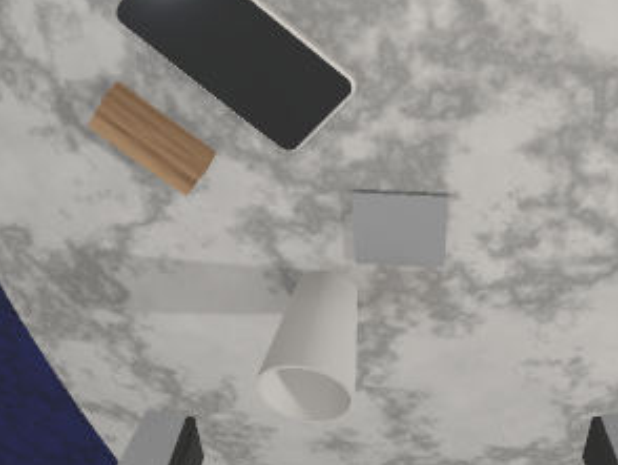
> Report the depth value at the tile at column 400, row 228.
43 centimeters.
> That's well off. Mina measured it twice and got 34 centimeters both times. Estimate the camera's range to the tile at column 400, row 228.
34 centimeters.
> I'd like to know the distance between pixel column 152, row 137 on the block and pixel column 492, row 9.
18 centimeters.
